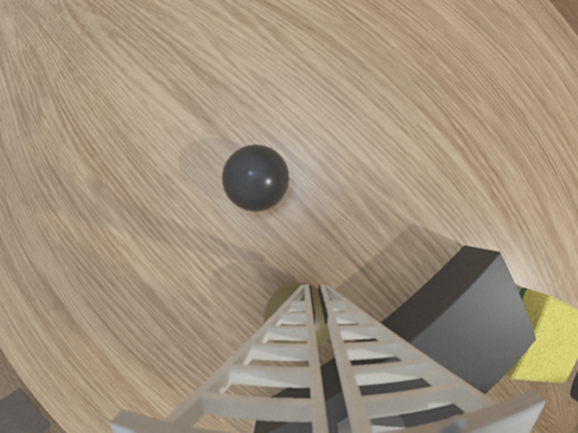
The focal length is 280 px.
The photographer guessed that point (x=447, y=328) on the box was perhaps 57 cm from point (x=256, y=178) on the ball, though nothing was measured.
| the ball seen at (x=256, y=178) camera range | 14 cm |
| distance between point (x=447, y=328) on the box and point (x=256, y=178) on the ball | 14 cm |
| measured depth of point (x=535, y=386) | 18 cm |
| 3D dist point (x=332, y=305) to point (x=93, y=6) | 36 cm |
